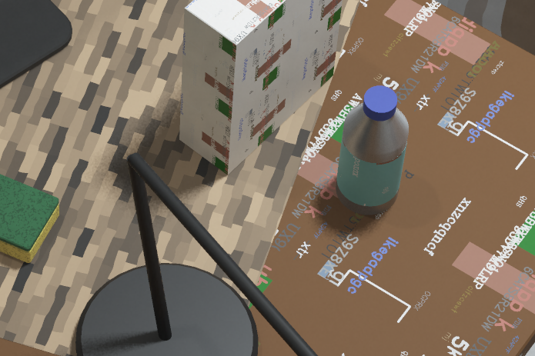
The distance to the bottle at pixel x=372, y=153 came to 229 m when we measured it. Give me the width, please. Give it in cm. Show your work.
229 m can't be right, so I'll go by the picture.
Distance ≈ 228.9 cm
Endpoints: (341, 145), (404, 155)
Size in pixels = √((404 - 341)² + (155 - 145)²) = 64 px
Focal length ≈ 2510 px
Physical size = distance × size in pixels / focal length = 228.9 × 64 / 2510 = 5.8 cm
